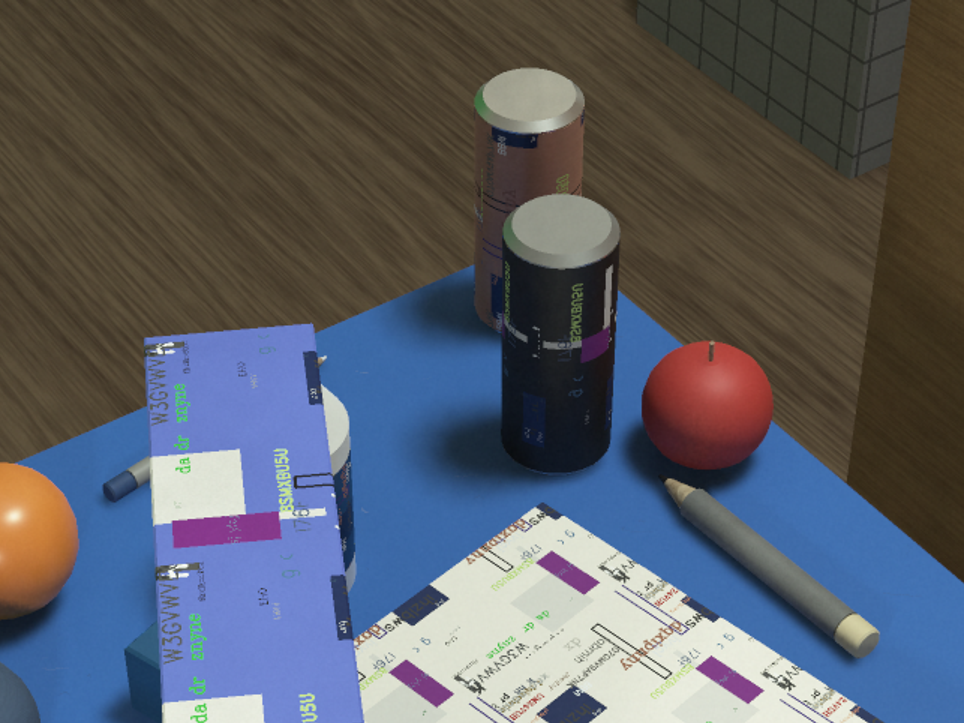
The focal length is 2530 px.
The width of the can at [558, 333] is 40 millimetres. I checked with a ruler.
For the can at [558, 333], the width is 40 millimetres.
